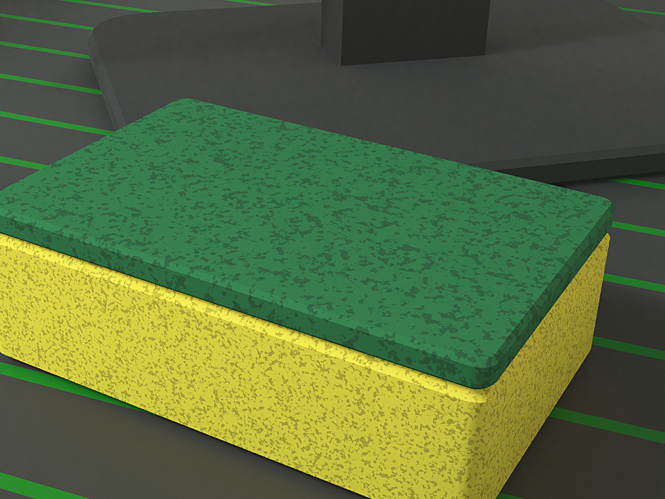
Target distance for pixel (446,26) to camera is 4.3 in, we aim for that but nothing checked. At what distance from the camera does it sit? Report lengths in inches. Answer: ~15.7 in
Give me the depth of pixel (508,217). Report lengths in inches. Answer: ~9 in
